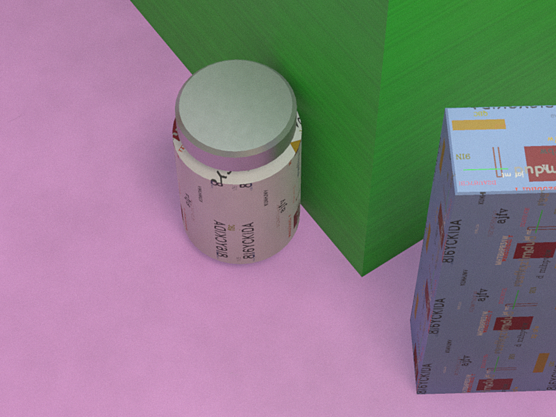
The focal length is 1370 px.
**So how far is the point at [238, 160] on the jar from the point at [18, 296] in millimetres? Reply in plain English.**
About 147 millimetres, straight-line.

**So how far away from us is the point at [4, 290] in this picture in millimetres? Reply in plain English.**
684 millimetres, roughly.

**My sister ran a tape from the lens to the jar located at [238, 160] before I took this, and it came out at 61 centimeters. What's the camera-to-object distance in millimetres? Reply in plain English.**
That's 610 millimetres.

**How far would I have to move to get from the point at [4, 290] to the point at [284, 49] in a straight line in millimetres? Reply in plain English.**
I get 189 millimetres.

